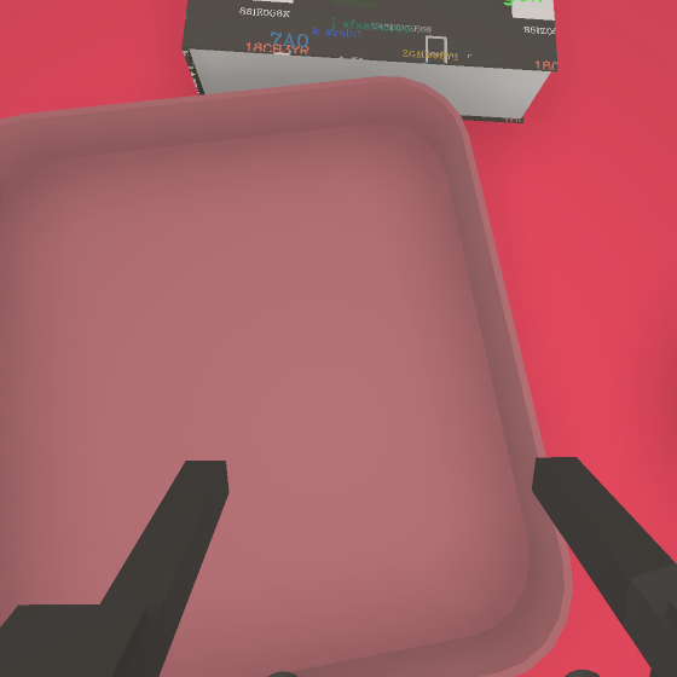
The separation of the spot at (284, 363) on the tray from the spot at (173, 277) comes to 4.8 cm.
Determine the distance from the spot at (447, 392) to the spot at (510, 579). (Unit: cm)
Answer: approx. 5.9 cm
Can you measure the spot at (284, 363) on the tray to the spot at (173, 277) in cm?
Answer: 4.8 cm
